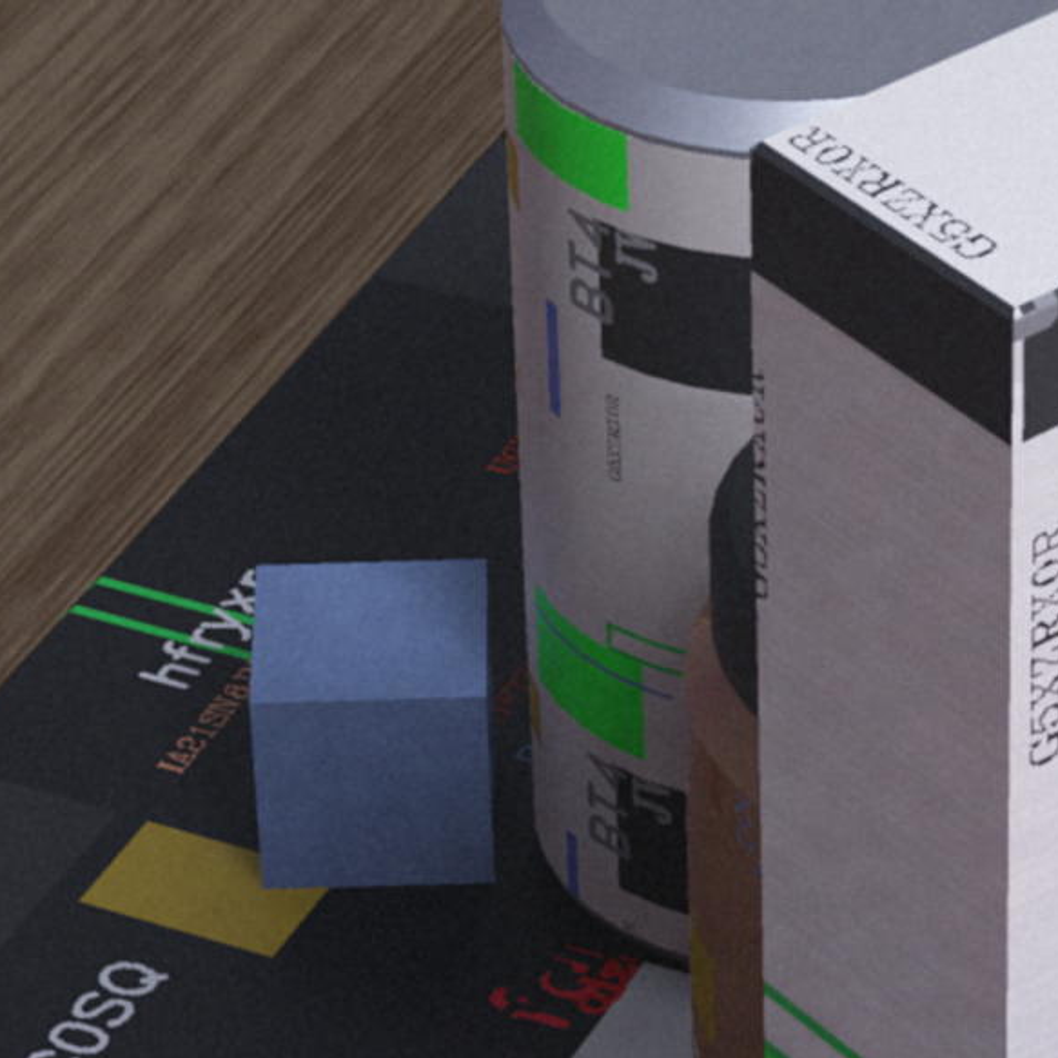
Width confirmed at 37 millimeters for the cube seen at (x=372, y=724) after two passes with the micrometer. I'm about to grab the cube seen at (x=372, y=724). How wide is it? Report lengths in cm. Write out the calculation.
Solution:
True size ≈ 3.7 cm (as stated)
There's nothing to calculate: the width is 3.7 cm.
